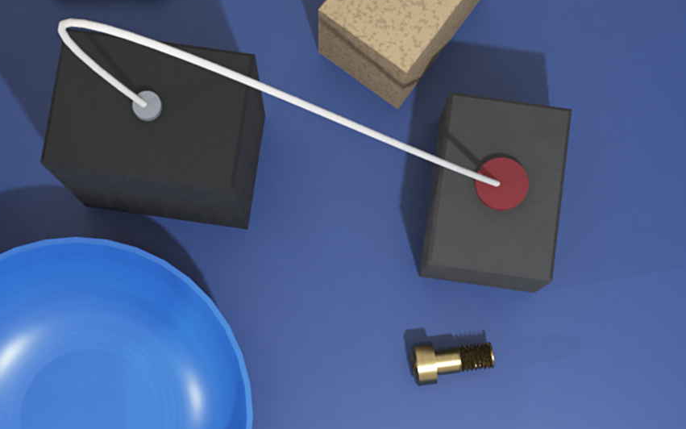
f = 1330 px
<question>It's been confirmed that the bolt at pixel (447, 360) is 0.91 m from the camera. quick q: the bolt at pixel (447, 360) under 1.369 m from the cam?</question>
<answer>yes</answer>
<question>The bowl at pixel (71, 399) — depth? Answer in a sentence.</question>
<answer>The depth is 0.92 m.</answer>
